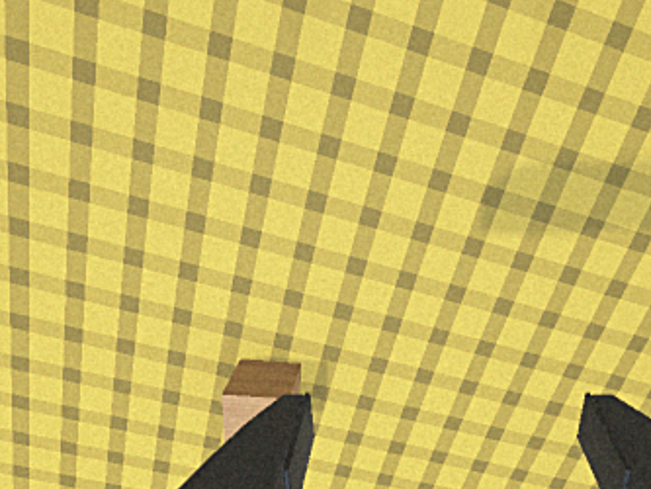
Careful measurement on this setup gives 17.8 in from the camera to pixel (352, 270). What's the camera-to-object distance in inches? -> 17.8 in
